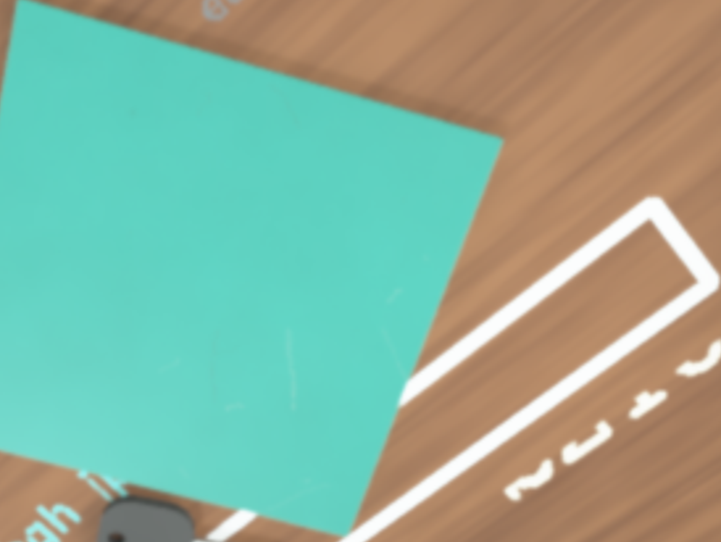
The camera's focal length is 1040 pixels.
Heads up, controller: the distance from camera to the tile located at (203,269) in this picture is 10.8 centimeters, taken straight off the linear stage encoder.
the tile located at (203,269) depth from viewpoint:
10.8 centimeters.
